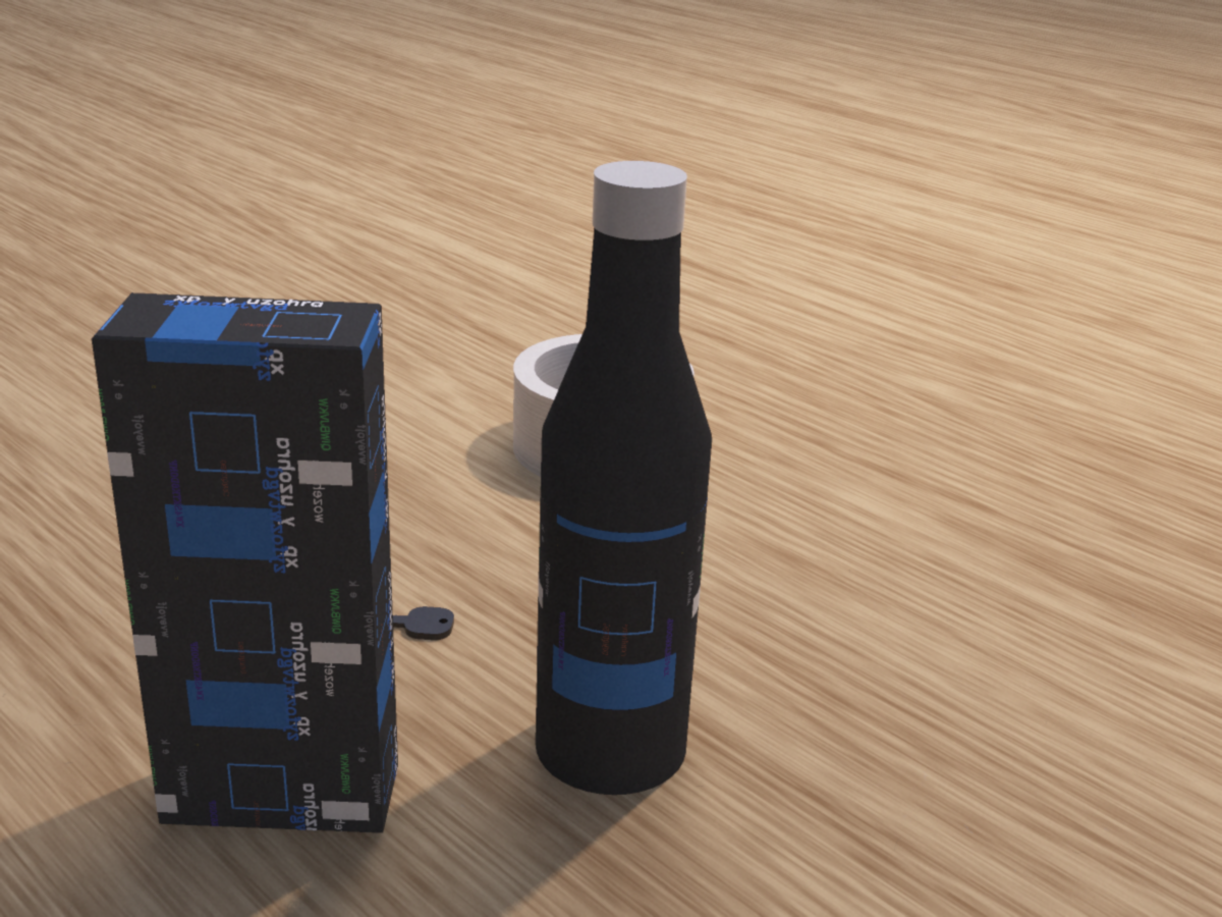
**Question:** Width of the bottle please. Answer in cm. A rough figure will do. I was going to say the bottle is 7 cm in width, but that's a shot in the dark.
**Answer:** Around 6 cm across.

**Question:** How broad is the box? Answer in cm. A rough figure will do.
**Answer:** Somewhere near 9 cm.

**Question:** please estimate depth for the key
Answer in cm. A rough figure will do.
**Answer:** About 62 cm.

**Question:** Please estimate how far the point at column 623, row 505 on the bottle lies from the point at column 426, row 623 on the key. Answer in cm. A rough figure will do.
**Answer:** Looks like 18 cm.

